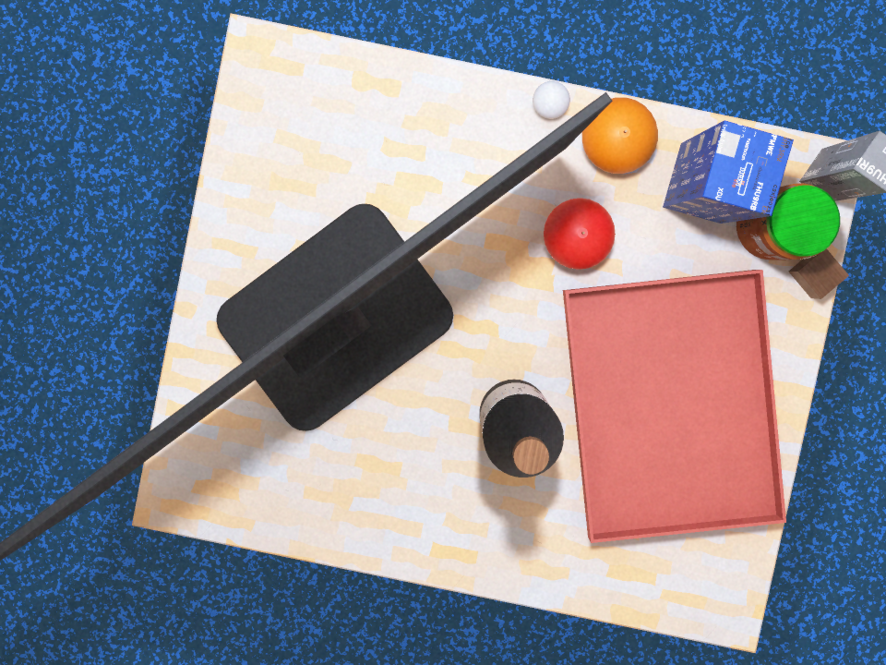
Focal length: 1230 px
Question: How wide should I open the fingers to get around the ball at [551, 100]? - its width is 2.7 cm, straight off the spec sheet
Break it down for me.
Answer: Real size ≈ 2.7 cm (as stated)
There's nothing to calculate: the width is 2.7 cm.
